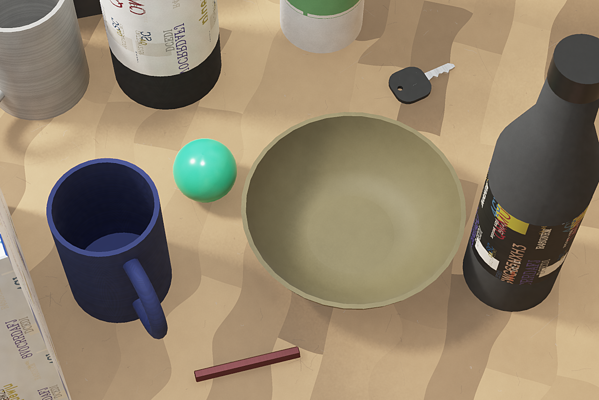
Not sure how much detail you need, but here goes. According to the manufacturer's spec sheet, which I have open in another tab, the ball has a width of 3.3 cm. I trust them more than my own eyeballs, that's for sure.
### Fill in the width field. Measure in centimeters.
3.3 cm wide.

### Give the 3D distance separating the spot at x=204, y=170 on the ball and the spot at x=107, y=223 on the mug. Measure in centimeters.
I get 5.7 cm.

